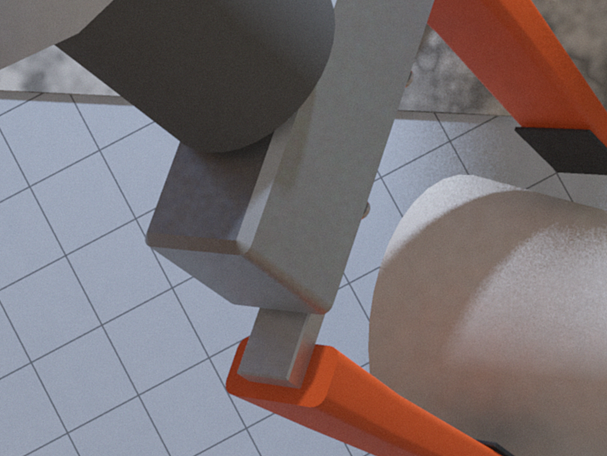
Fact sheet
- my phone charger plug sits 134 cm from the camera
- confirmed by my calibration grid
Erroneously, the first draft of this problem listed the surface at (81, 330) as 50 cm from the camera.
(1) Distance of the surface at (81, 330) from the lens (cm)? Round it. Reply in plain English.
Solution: The depth of the surface at (81, 330) is 63 cm.
